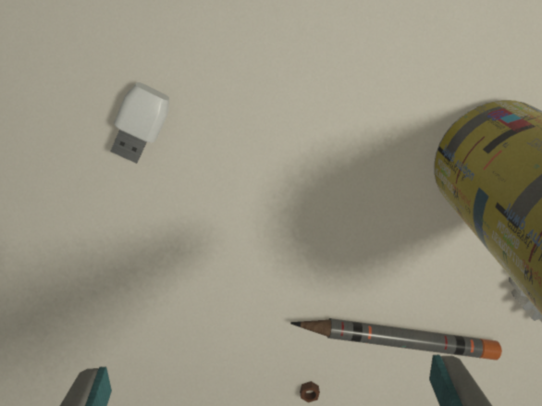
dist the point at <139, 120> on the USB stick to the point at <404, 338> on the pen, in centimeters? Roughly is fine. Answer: 17
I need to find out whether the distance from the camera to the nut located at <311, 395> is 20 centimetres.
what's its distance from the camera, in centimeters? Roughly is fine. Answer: 28
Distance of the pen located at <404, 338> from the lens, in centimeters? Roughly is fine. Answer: 26
